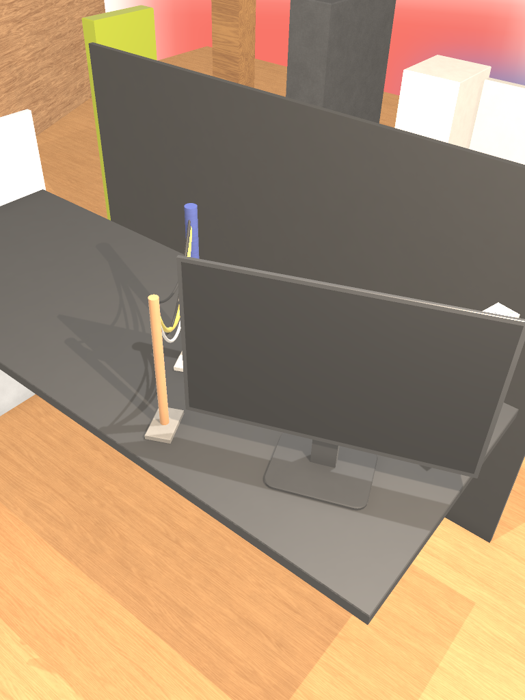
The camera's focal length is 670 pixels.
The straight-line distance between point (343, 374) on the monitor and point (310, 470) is 0.9 feet.
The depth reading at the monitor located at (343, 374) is 4.1 feet.
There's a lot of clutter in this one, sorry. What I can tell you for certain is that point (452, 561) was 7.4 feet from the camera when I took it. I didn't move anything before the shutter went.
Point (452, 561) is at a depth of 7.4 feet.
